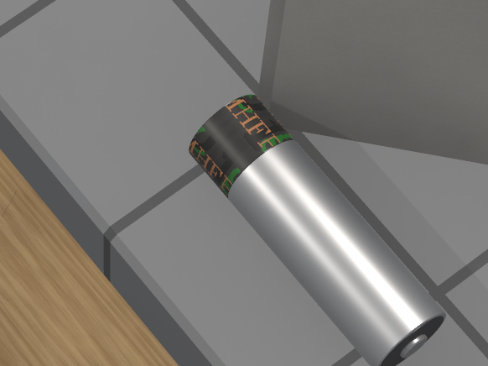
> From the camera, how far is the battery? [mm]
About 510 mm.
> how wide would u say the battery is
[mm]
I'd say 21 mm.
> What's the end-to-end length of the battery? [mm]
I make the battery about 72 mm.
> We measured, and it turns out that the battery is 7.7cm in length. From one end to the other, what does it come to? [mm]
No need to estimate: it's 77 mm.
